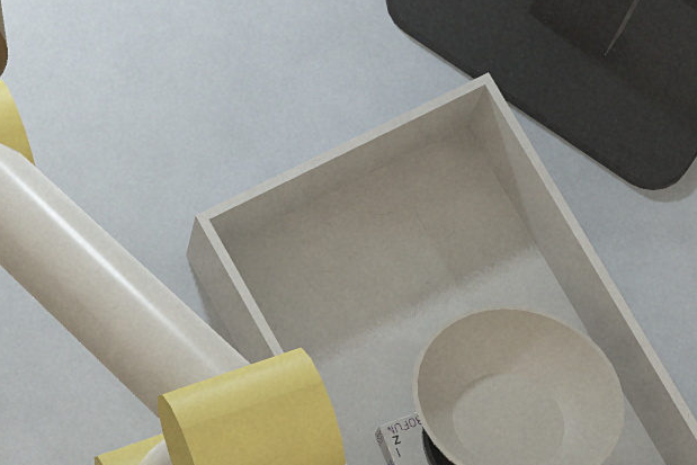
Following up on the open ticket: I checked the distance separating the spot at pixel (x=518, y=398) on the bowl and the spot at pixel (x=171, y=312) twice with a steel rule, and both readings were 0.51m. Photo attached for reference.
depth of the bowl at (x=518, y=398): 2.14m
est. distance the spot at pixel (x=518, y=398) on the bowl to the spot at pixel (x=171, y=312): 0.51m
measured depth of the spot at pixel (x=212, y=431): 1.6m
